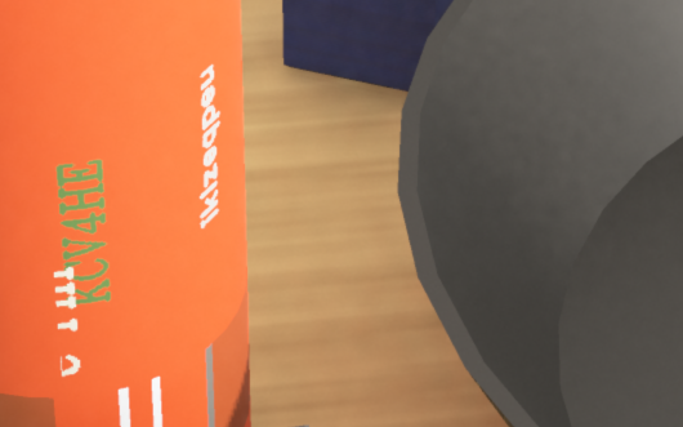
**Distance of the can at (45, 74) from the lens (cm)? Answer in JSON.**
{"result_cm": 35.4}

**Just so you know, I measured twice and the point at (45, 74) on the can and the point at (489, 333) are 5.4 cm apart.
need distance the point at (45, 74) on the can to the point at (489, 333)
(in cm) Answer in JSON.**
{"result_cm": 5.4}

